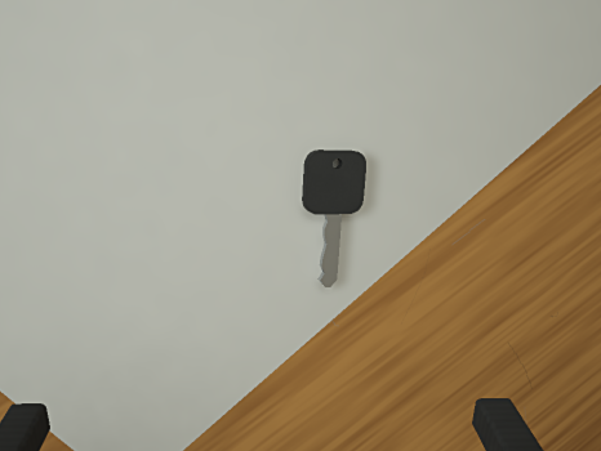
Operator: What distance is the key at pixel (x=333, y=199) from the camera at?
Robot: ~211 millimeters
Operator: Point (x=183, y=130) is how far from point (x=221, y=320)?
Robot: ~75 millimeters
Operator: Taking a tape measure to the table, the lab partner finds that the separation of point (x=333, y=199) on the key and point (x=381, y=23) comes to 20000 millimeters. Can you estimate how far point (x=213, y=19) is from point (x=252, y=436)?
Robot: ~166 millimeters
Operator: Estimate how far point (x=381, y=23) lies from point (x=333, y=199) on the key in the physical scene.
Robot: 20000 millimeters can't be right. It looks like about 68 millimeters.
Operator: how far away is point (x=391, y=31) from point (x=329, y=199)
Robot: ~67 millimeters
